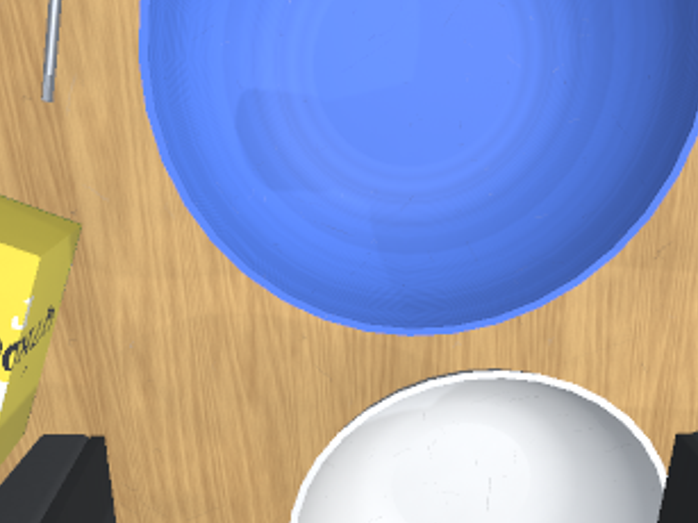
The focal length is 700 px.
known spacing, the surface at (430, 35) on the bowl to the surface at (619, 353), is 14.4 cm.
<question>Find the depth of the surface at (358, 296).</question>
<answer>23.8 cm</answer>
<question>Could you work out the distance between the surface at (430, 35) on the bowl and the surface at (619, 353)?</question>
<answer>14.4 cm</answer>
